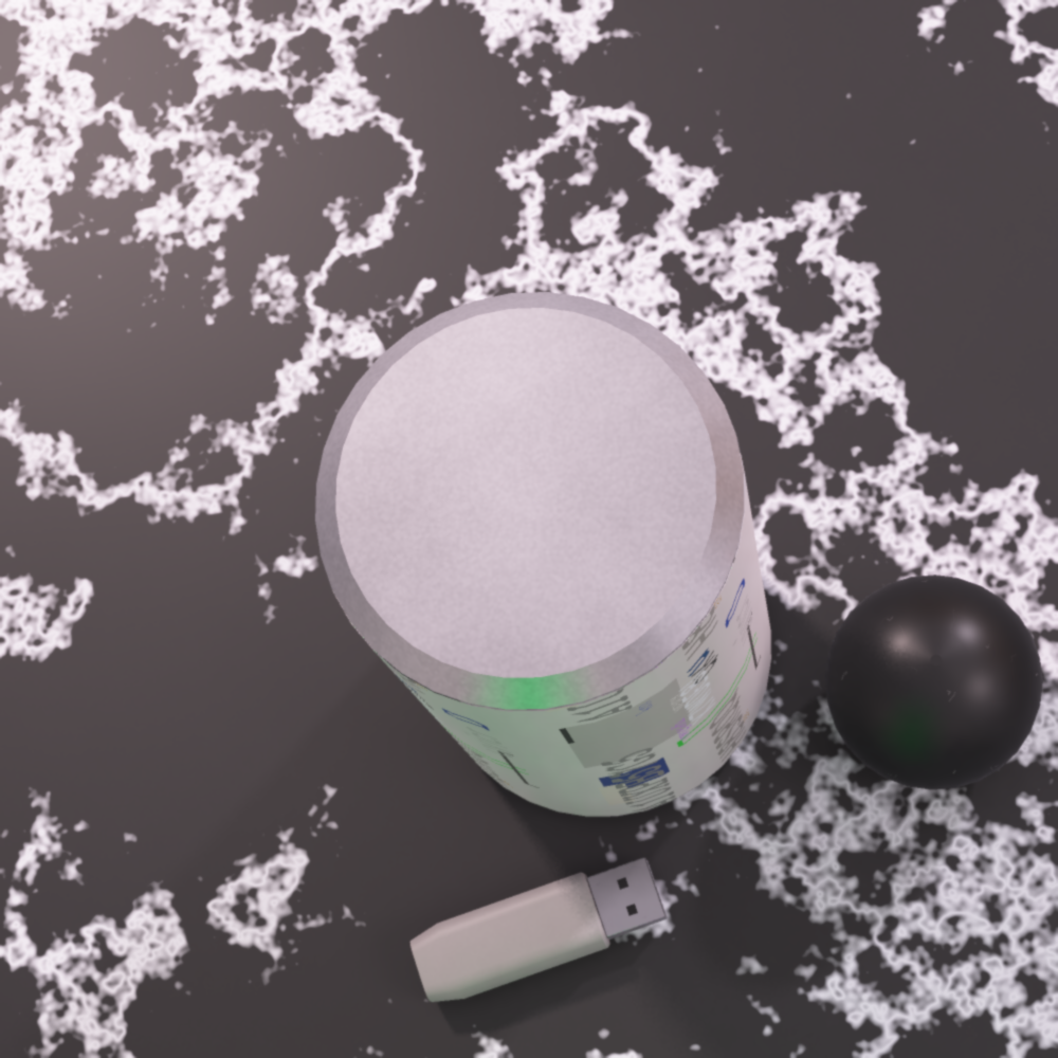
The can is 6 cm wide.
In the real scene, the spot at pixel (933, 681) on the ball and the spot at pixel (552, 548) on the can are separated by 9.4 cm, point to point.
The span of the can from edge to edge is 6 cm.
